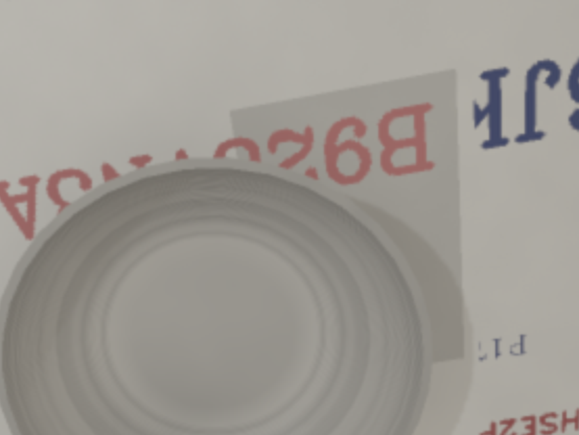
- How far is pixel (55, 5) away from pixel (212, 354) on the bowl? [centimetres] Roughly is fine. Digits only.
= 13
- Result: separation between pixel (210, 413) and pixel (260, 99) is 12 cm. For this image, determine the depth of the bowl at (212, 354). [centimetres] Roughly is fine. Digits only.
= 24
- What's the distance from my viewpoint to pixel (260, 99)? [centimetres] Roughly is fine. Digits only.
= 23
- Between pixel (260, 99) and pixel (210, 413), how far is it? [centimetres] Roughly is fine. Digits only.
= 12
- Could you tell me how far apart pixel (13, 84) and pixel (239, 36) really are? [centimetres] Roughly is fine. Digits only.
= 8
